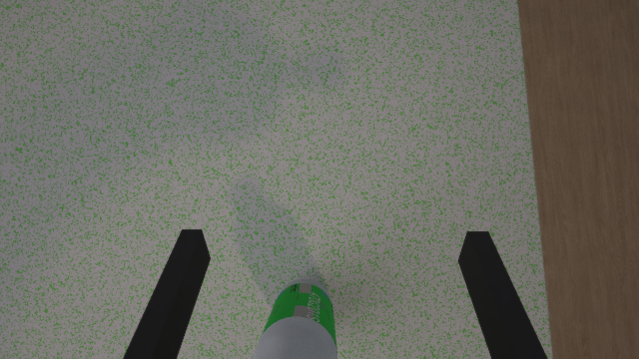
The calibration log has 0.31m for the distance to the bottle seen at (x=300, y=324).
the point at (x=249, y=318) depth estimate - 0.464m
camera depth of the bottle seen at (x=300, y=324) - 0.31m
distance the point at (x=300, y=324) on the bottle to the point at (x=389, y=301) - 0.188m
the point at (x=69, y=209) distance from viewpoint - 0.468m
